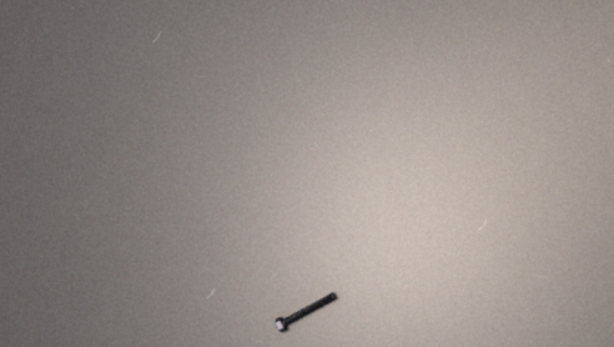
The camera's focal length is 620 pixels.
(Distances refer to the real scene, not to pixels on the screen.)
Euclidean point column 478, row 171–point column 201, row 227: 17 cm.
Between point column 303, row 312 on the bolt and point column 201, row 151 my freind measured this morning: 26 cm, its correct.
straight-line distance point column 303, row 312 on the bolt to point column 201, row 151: 26 cm.
